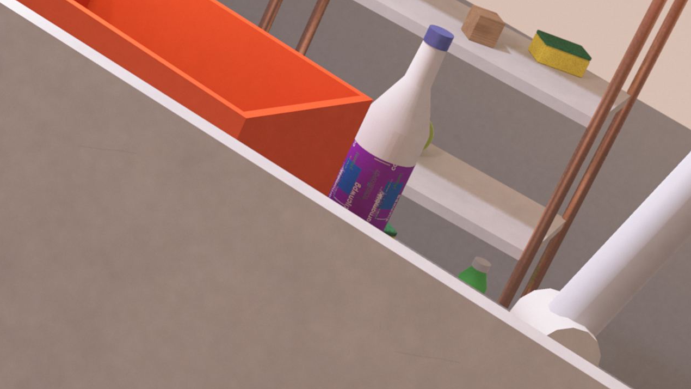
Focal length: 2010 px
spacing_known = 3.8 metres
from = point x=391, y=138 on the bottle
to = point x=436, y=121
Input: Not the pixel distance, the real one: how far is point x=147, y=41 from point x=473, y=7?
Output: Measured in 3D, the distance from point x=147, y=41 to point x=473, y=7 is 1.22 metres.
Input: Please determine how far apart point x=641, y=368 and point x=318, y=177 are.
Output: From point x=641, y=368 to point x=318, y=177 it is 2.84 metres.
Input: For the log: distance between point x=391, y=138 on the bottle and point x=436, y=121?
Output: The straight-line distance between point x=391, y=138 on the bottle and point x=436, y=121 is 3.8 metres.
